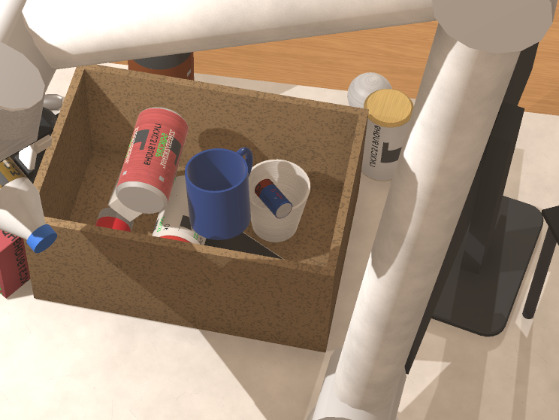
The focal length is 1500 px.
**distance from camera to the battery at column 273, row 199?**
1.88 m.

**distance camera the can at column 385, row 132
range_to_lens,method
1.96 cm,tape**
About 1.96 m, going by the photo. Is 1.96 cm a typo?

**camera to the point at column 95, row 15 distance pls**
1.27 m.

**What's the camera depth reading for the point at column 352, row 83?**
2.09 m.

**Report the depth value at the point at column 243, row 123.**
1.95 m.

